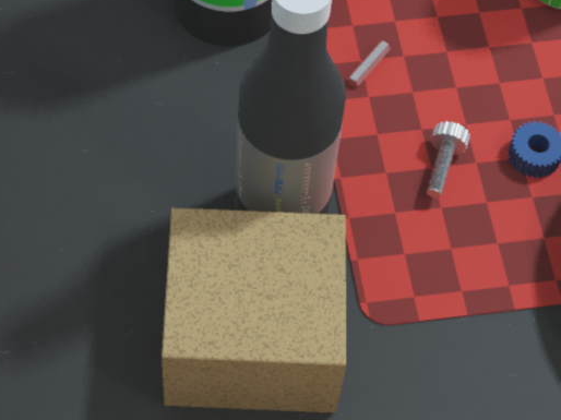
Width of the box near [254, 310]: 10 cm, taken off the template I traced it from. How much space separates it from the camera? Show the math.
Real size = 10.0 cm (your figure)
Edges: (165, 306), (345, 314)
Size in the image = √((345 - 165)² + (314 - 306)²) = 180 px
Focal length ≈ 1440 px
Depth = focal length × real size / size in the image = 1440 × 10.0 / 180 = 80.0 cm
